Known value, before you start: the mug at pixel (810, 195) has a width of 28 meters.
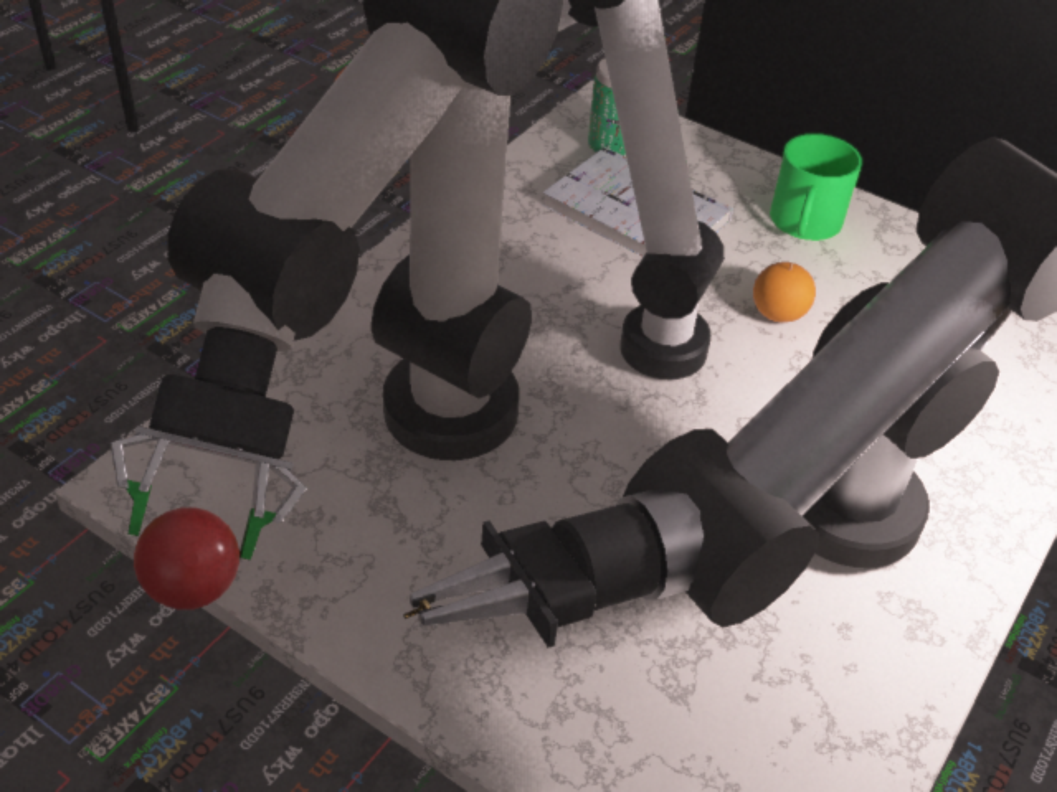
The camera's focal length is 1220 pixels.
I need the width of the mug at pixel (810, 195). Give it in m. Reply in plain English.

That 28 meters doesn't fit this picture. I'd estimate 0.09 meters.

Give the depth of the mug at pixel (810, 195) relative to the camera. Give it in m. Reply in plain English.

It's roughly 1.39 meters from the lens.

